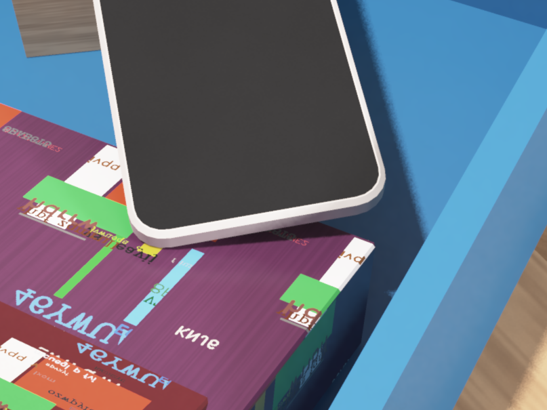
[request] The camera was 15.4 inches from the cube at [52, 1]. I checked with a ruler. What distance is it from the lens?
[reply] 15.4 inches.
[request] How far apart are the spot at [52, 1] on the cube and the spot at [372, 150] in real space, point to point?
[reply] Around 4.8 inches.
